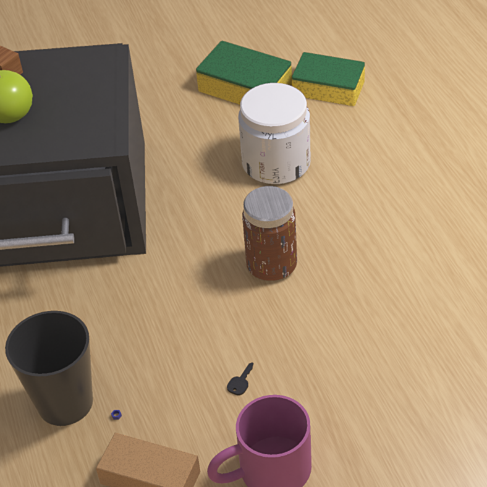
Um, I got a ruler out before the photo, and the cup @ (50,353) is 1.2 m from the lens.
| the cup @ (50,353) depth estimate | 1.2 m |
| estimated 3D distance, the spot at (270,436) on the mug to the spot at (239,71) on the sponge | 0.6 m |
